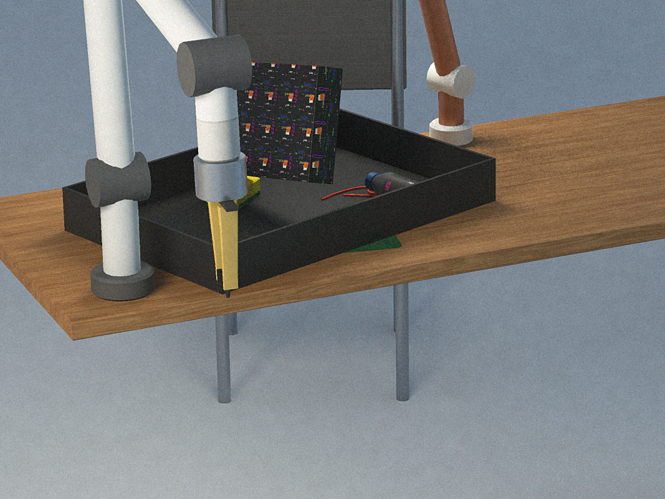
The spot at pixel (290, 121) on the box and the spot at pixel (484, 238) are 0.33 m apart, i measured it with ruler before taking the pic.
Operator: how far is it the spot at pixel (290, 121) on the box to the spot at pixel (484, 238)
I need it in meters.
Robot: 0.33 m
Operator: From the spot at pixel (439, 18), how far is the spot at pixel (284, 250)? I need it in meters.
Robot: 0.6 m
